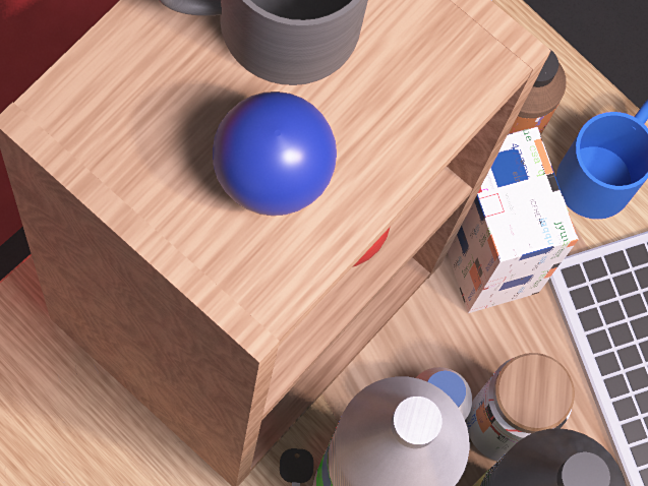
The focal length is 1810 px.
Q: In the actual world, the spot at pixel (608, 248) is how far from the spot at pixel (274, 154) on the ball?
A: Approximately 60.1 cm
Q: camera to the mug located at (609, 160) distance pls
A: Approximately 150.7 cm
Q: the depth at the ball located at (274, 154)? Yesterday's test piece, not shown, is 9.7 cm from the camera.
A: Approximately 93.4 cm
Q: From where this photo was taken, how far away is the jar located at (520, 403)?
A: Approximately 131.2 cm
